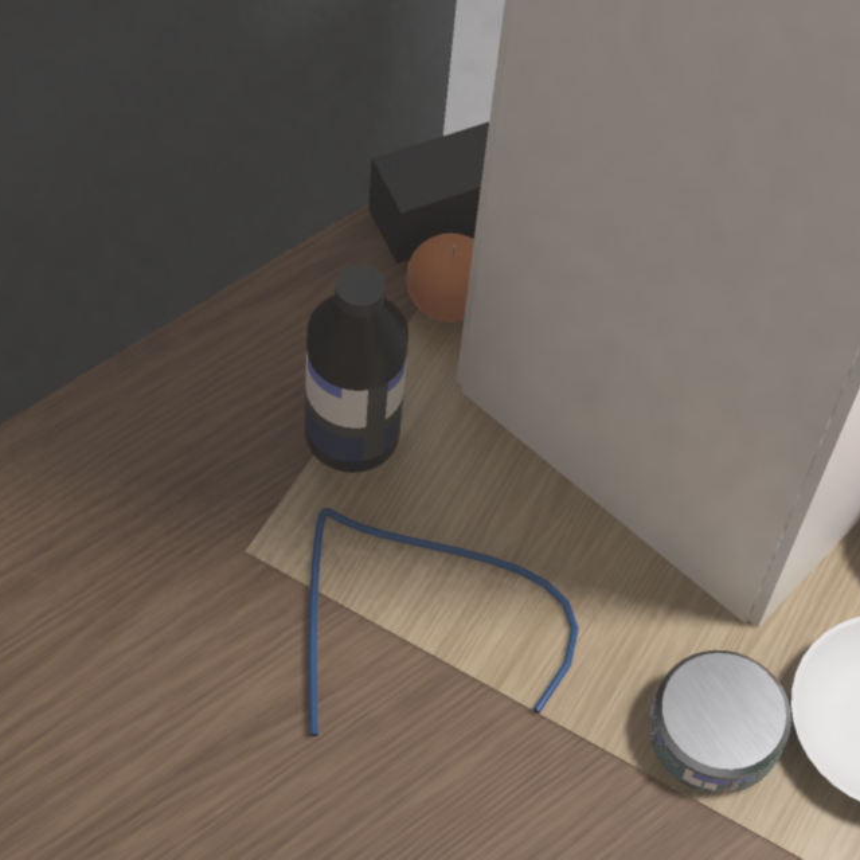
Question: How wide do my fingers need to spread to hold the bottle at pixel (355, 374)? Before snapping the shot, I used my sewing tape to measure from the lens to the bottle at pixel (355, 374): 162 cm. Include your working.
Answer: Depth ≈ 162.0 cm (from the question)
Opposite edges: (307, 367), (405, 370)
Span in pixels = √((405 - 307)² + (370 - 367)²) = 98 px
Focal length ≈ 2270 px
True span = depth · span in pixels / focal length = 162.0 · 98 / 2270 = 7.0 cm
